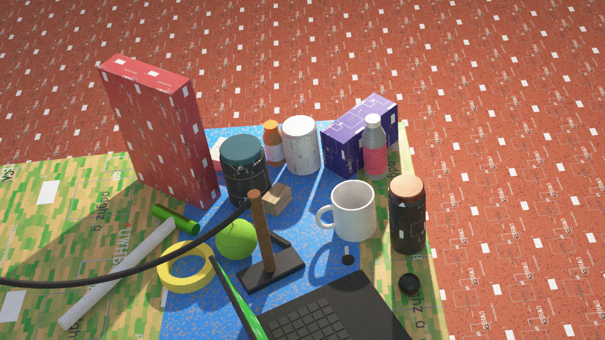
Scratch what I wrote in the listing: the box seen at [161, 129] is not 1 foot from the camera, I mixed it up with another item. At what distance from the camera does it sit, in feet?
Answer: Maybe 4.6 feet.
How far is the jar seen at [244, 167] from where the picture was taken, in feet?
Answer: I'd say 4.6 feet.
